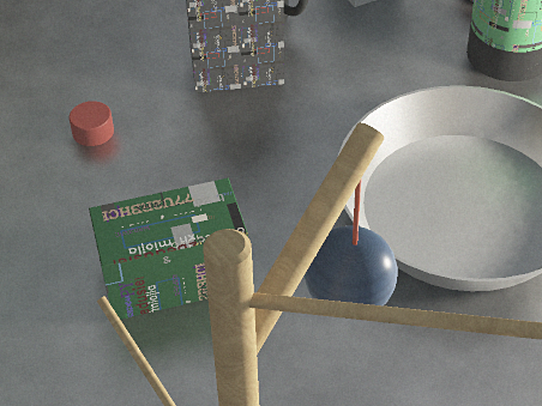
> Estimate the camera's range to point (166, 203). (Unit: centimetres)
92.1 centimeters
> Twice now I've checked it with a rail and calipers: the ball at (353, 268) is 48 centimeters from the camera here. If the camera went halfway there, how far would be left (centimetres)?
24 centimeters
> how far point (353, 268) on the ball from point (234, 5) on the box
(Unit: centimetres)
60.7 centimeters
